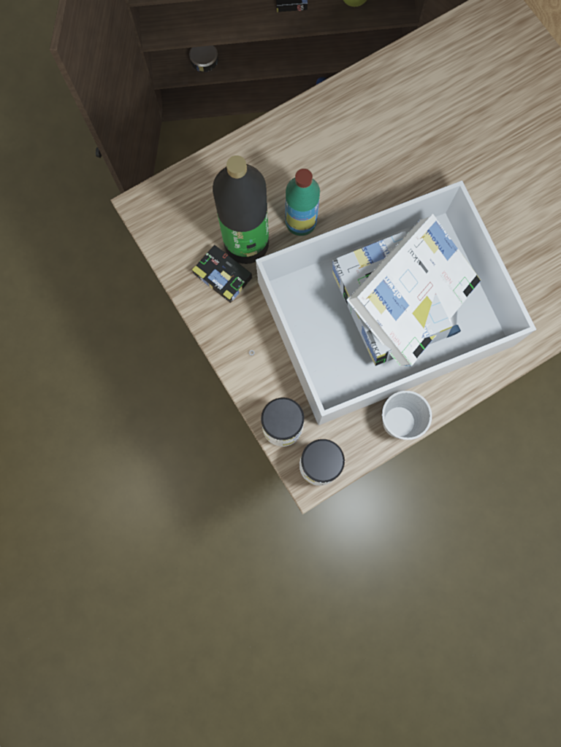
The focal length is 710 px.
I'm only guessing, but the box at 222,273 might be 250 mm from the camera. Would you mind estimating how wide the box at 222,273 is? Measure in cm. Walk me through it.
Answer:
Depth ≈ 134.0 cm
Endpoints: (202, 258), (242, 289)
Apparent size = √((242 - 202)² + (289 - 258)²) = 51 px
Real size = depth × apparent size / focal length = 134.0 × 51 / 710 = 9.6 cm
